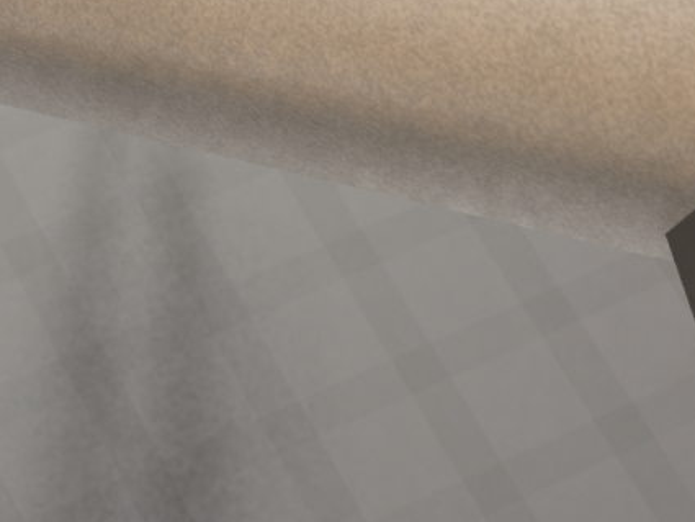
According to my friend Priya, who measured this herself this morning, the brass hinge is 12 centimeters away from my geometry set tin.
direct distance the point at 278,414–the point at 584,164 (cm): 40.7
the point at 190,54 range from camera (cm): 22.4
